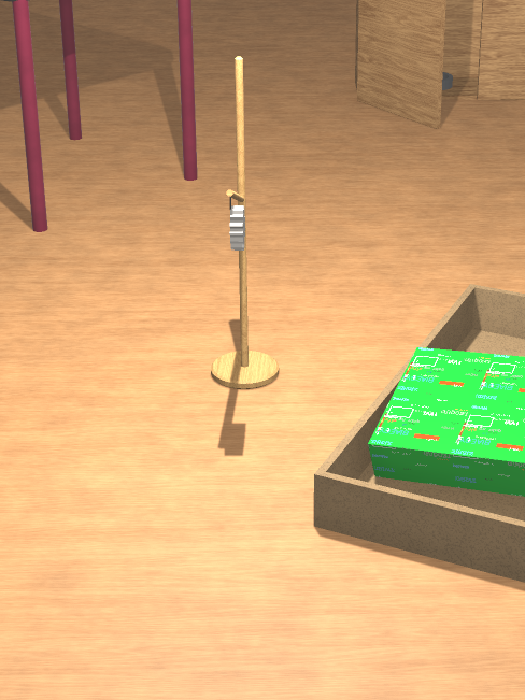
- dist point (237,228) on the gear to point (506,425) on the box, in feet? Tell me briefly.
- My estimate is 1.4 ft.
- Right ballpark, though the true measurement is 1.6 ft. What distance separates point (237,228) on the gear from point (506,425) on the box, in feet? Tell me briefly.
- From what you told me, 1.6 ft.
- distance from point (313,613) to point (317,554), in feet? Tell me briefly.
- I get 0.4 ft.
